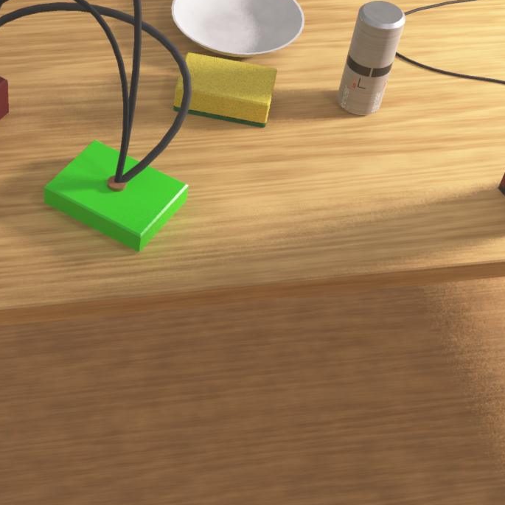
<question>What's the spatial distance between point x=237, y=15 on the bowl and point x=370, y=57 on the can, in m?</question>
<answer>0.25 m.</answer>
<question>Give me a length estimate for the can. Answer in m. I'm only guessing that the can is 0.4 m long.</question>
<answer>0.14 m.</answer>
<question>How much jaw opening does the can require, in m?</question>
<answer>0.05 m.</answer>
